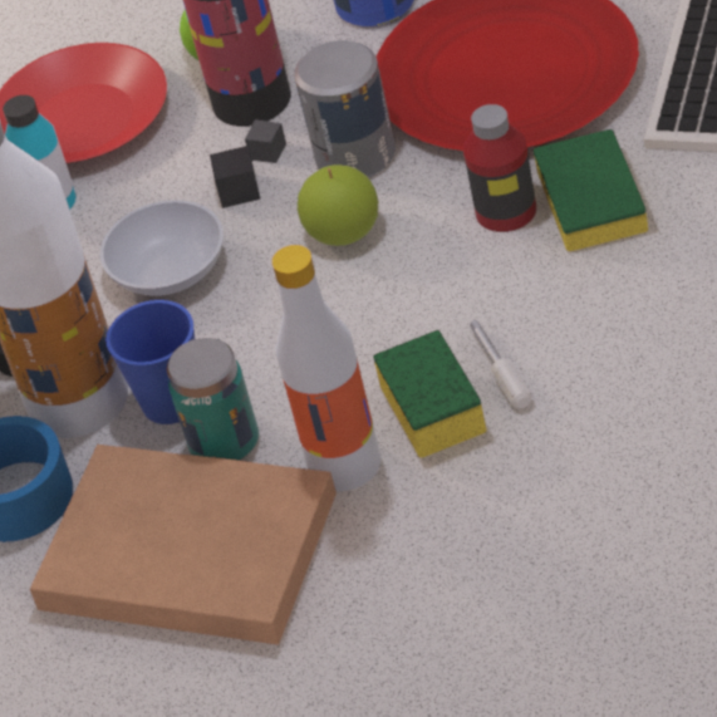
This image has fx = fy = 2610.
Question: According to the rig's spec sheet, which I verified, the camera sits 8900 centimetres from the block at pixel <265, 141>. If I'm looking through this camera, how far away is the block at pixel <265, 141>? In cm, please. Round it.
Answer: I think there's been a mix-up: it looks like 236 centimetres, not 8900 centimetres.

